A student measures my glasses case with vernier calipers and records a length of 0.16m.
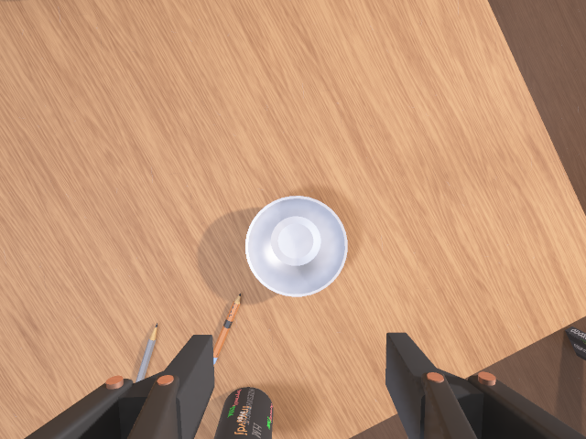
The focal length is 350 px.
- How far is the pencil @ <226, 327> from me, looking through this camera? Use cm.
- ~44.5 centimeters
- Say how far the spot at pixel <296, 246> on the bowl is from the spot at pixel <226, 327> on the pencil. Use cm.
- ~13.6 centimeters
